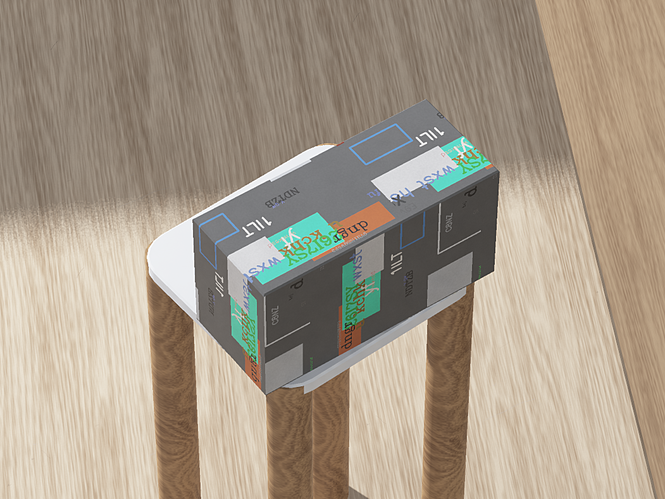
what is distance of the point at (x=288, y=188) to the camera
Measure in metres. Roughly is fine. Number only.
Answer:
1.5
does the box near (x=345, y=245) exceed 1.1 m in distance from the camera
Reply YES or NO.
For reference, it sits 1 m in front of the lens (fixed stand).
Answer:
NO
